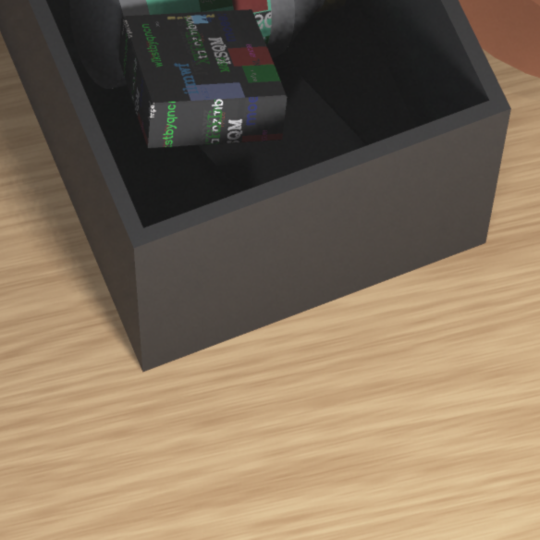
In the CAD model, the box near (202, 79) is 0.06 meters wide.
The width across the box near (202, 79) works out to 0.06 meters.
